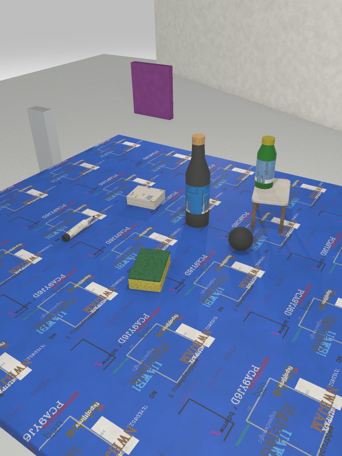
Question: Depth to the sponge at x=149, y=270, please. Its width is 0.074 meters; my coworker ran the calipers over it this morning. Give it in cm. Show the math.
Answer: Physical size: about 7.4 cm (given)
Edge pixels: (132, 267), (167, 271)
Apparent size = sqrt((167 - 132)^2 + (271 - 267)^2) = 35 px
Focal length: about 420 px
Depth = focal length * physical size / apparent size = 420 * 7.4 / 35 = 88.8 cm
